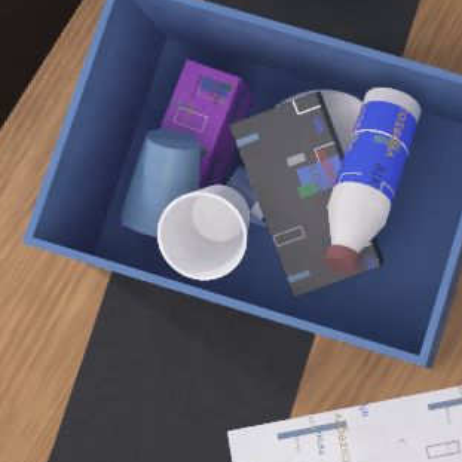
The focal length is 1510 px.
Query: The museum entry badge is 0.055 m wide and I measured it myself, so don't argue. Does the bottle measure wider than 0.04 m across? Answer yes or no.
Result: Yes
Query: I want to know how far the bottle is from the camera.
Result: 1.36 m
